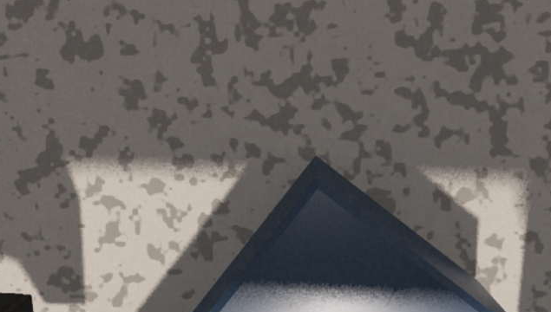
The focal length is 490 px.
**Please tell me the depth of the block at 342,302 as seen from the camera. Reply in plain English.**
It's roughly 7.7 cm from the lens.

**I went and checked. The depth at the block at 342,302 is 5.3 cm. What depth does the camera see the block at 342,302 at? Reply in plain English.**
Based on your figure, 5.3 cm.

